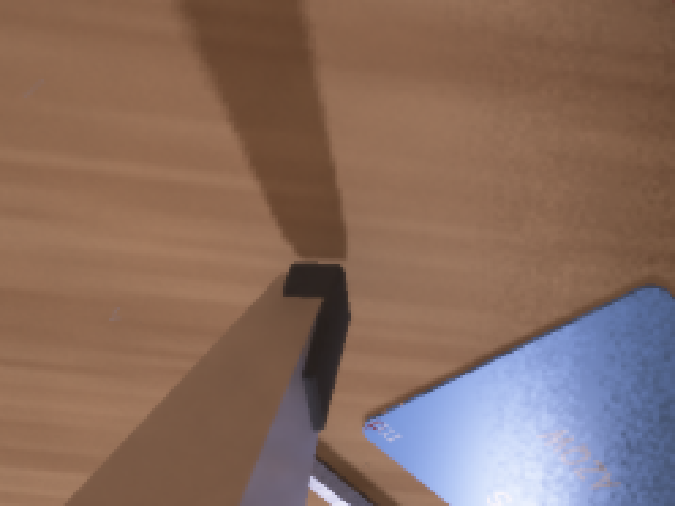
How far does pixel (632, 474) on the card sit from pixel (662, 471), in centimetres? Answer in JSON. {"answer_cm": 0.5}
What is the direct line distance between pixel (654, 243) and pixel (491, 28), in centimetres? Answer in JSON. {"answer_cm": 3.6}
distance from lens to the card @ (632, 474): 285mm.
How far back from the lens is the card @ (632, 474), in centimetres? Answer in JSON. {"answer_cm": 28.5}
